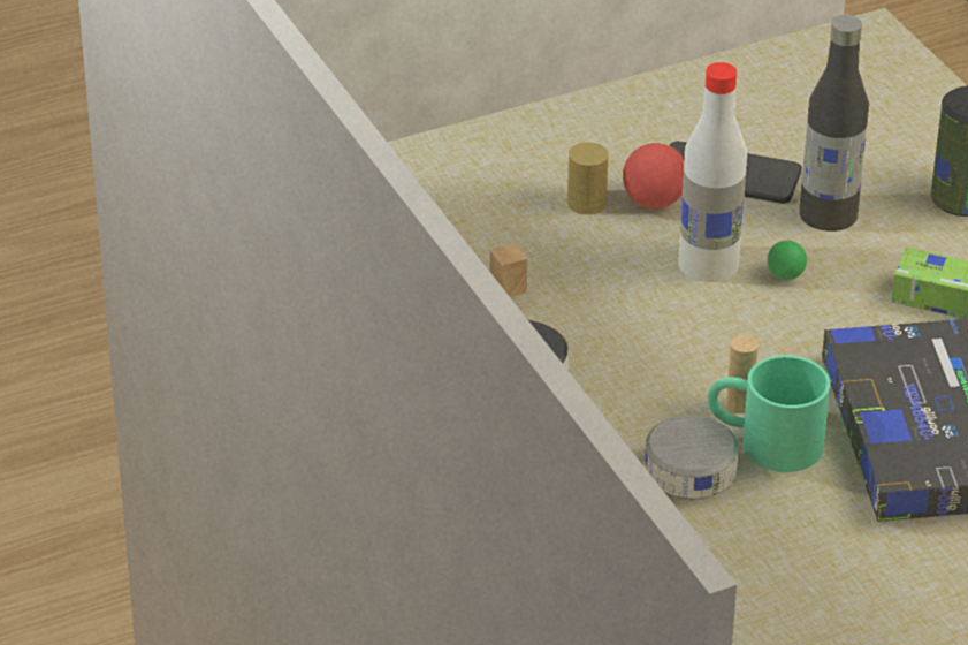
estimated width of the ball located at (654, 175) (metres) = 0.06
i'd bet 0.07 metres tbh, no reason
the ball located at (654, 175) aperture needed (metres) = 0.06
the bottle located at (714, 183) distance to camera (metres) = 2.99
